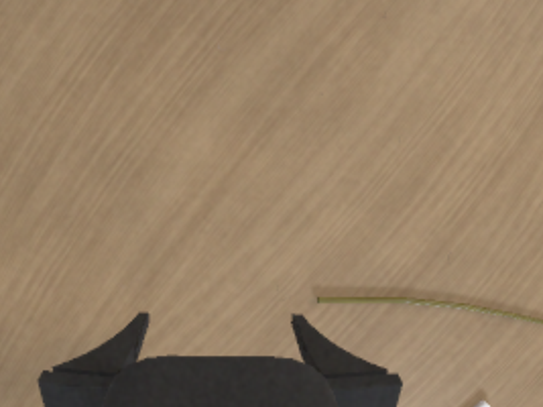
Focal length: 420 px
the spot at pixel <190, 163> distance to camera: 19.6 centimetres
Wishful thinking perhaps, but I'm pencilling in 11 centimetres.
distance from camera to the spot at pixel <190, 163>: 19.6 centimetres
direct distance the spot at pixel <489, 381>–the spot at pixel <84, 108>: 31.4 centimetres
